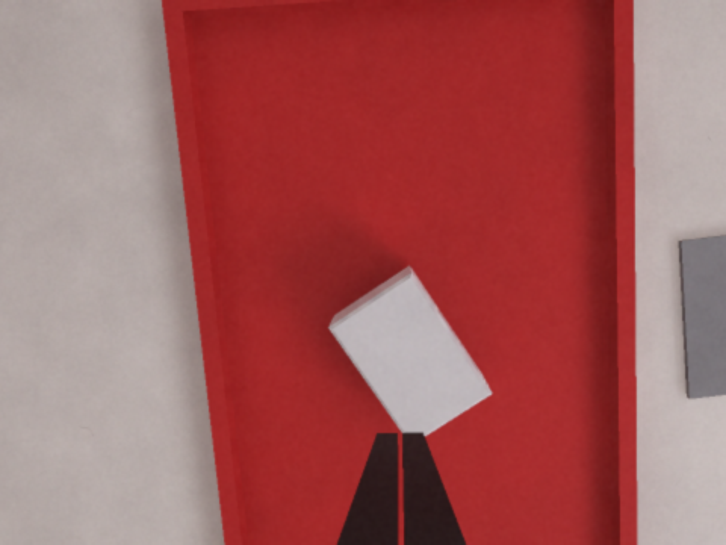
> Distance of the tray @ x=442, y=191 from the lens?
~21.2cm
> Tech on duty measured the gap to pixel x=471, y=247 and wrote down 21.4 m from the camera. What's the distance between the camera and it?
21.4 m can't be right. It looks like about 21.4cm.
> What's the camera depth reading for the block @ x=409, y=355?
~19.7cm
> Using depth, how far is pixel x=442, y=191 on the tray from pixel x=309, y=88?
~6.6cm
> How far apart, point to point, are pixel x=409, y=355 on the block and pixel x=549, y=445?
~8.1cm
